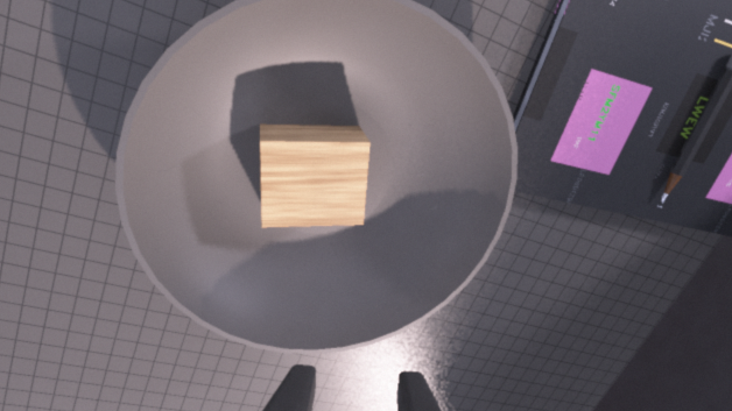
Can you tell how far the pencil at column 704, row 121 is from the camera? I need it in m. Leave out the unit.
0.289
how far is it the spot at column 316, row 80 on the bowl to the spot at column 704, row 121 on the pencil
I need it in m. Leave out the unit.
0.234
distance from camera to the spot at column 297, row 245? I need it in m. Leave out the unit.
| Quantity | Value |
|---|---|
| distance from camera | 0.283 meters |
0.283
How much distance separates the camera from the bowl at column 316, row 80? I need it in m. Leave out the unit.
0.245
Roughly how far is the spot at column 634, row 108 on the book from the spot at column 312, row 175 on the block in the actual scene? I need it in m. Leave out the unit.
0.195
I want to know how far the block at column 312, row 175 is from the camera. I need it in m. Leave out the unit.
0.236
